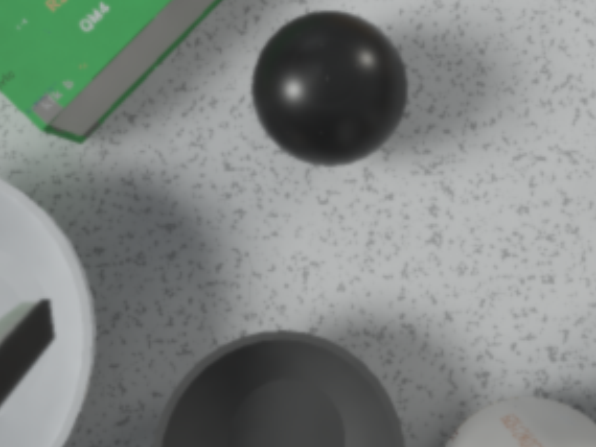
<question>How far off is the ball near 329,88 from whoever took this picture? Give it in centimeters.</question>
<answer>21.7 cm.</answer>
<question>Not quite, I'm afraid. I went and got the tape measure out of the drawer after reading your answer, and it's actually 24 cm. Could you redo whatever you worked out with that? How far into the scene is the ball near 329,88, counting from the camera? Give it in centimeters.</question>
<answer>24 cm.</answer>
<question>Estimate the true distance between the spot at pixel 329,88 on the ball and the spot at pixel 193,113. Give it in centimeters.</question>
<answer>8.9 cm.</answer>
